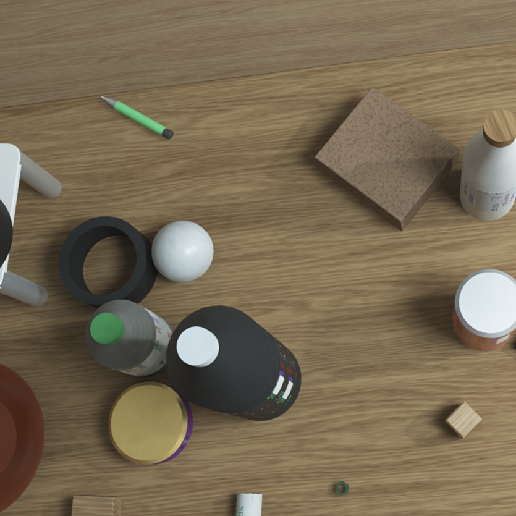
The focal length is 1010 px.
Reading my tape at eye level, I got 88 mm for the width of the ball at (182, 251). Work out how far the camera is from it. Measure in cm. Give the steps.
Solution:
Physical size ≈ 8.8 cm (your figure)
Edge pixels: (160, 273), (203, 230)
Size in pixels = √((203 − 160)² + (273 − 230)²) = 61 px
Depth = focal length × physical size / size in pixels = 1010 × 8.8 / 61 = 145.7 cm
